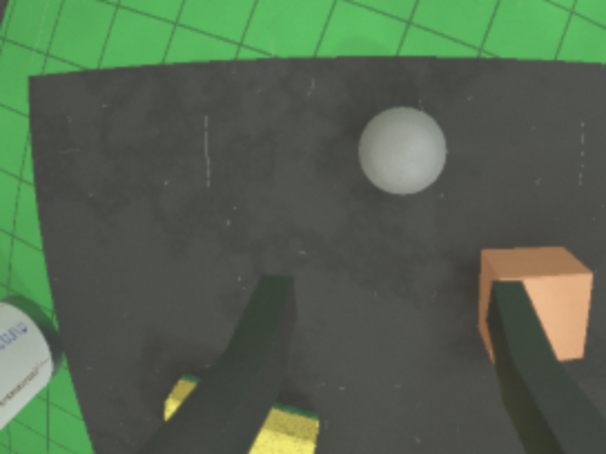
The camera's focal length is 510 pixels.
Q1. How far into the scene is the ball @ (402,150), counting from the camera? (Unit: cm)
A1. 20.9 centimetres

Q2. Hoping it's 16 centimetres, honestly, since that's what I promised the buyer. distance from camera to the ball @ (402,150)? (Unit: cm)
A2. 20.9 centimetres

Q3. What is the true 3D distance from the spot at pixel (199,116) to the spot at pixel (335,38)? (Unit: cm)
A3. 8 centimetres

